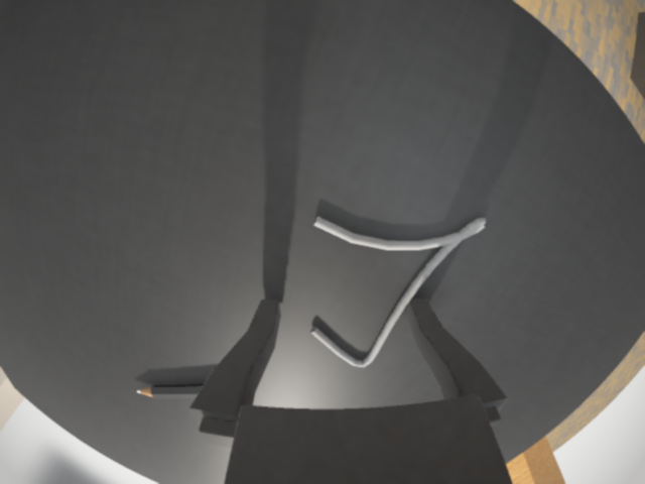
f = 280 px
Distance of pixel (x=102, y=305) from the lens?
14.6 cm

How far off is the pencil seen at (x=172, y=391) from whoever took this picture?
16.4 cm

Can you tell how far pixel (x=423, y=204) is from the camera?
11.1 cm

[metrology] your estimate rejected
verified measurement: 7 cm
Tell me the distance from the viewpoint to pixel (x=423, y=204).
7 cm

